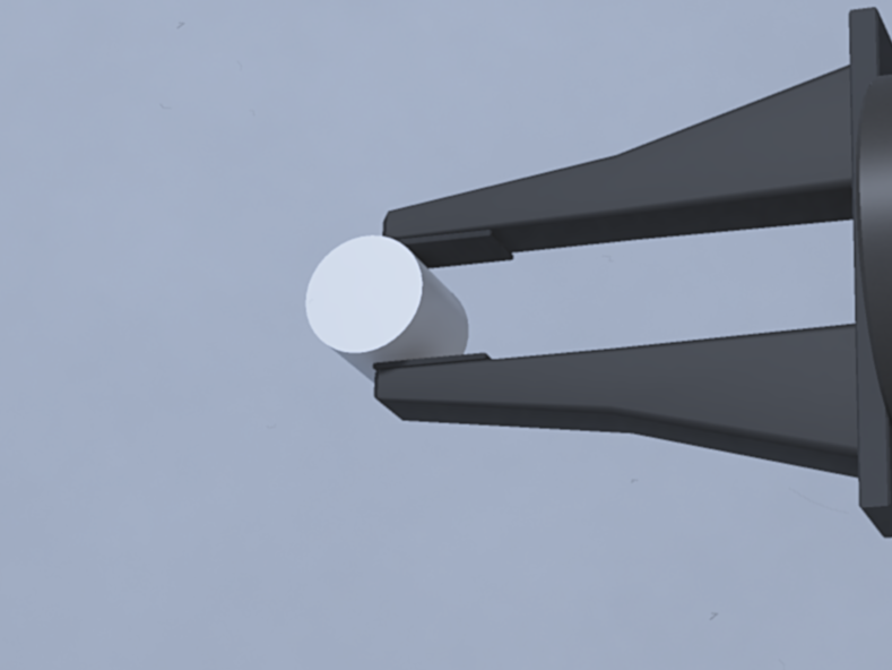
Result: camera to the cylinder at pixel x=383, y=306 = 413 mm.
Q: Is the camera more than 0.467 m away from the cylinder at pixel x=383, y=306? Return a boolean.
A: false
